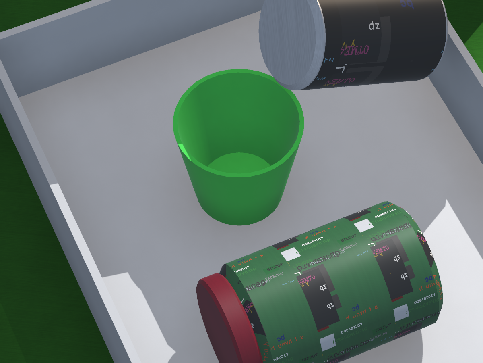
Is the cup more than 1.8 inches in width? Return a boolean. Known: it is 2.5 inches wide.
True
